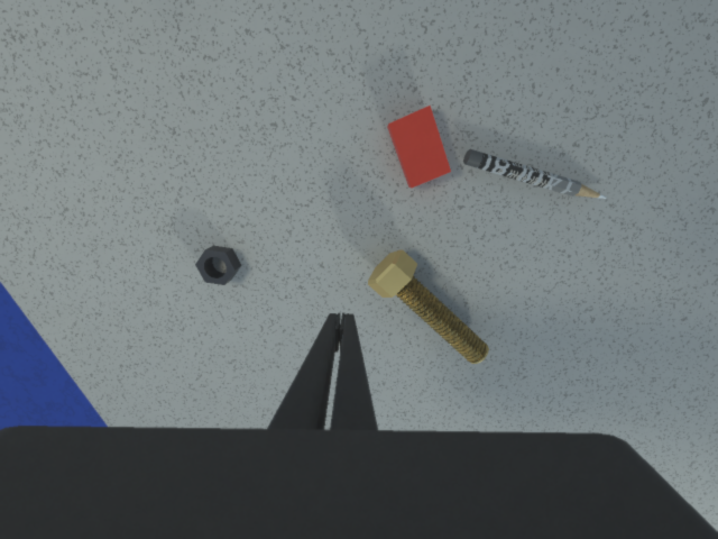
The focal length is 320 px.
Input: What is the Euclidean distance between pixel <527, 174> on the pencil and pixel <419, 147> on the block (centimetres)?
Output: 7.7
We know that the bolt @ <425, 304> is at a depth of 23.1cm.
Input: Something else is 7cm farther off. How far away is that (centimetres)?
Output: 30.1
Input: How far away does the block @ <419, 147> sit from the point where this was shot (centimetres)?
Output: 20.7
